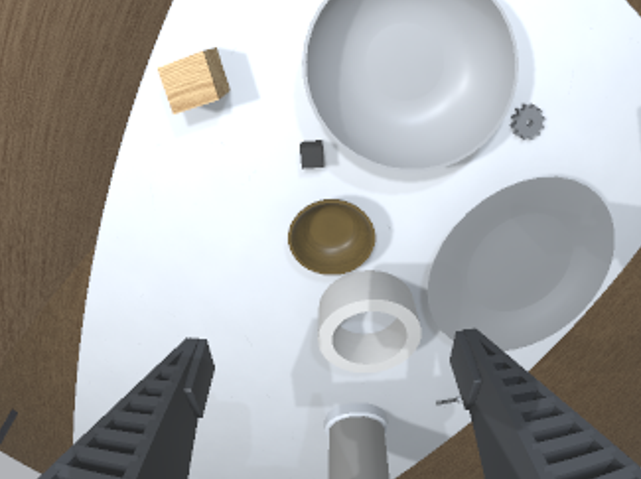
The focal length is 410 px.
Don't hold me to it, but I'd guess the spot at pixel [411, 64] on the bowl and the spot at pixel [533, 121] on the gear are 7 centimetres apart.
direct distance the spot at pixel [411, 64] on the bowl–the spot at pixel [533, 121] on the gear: 13 centimetres
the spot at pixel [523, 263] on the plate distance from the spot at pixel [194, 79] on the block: 37 centimetres
